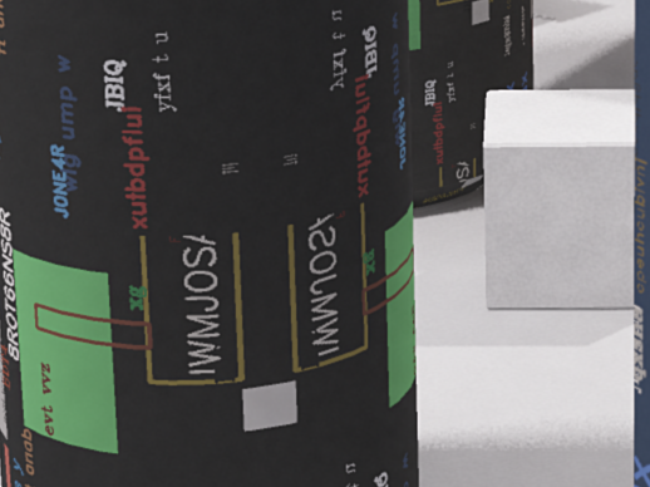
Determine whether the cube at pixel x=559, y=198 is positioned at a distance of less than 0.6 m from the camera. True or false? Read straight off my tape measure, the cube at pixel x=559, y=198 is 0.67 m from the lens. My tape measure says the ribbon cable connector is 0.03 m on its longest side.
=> false
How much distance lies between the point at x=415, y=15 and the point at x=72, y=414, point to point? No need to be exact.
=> 0.21 m
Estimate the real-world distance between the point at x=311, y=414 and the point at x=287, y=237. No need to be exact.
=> 0.03 m
